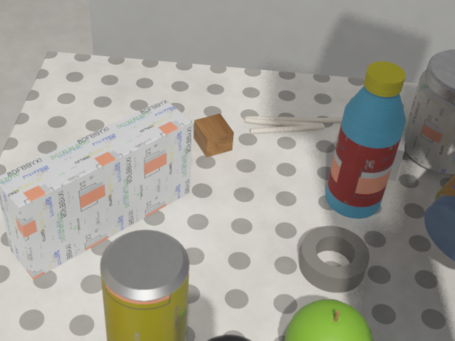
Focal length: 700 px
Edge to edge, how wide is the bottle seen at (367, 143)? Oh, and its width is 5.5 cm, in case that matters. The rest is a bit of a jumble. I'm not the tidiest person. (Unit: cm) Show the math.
Actual size = 5.5 cm (your figure)
No estimate is needed, so the answer is 5.5 cm.
